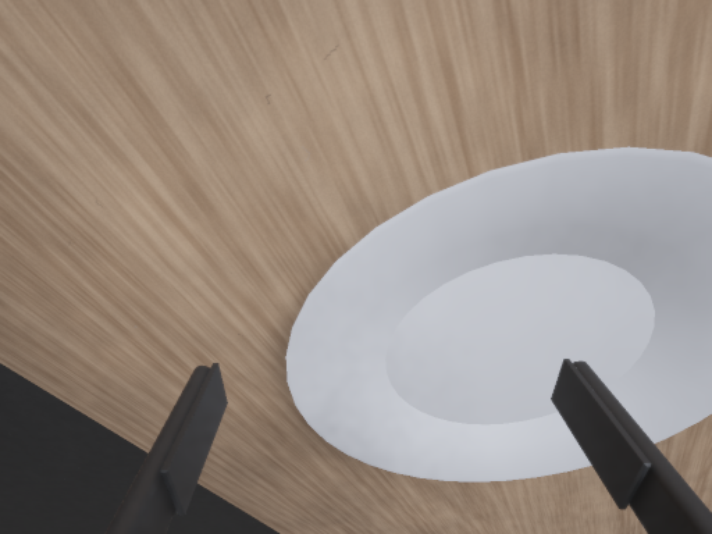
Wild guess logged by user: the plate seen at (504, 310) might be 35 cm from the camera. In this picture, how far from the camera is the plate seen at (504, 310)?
17.7 cm
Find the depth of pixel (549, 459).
24.7 cm
